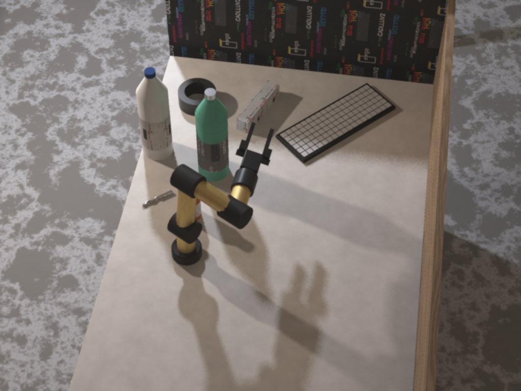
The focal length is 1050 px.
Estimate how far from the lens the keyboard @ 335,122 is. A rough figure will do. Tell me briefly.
The camera is 3.1 m from the keyboard @ 335,122.

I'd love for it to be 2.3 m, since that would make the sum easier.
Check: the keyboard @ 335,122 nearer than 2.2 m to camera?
No.

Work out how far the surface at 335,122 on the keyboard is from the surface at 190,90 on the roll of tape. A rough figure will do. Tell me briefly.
I get 0.5 m.

